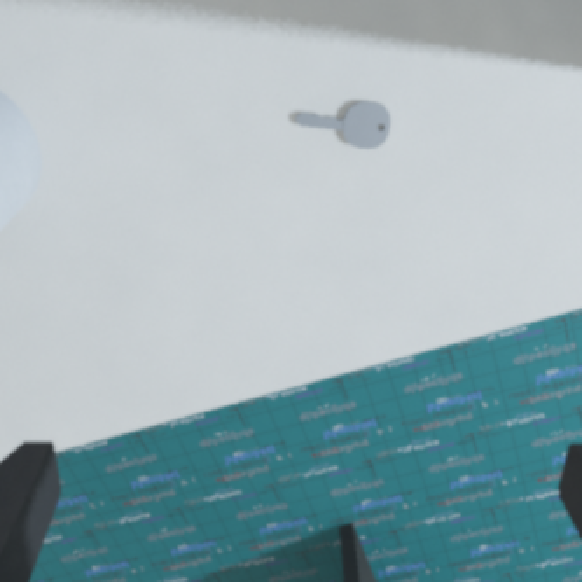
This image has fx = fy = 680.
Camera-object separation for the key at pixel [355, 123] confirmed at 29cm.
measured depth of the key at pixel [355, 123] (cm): 29
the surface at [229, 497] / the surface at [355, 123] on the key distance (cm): 107
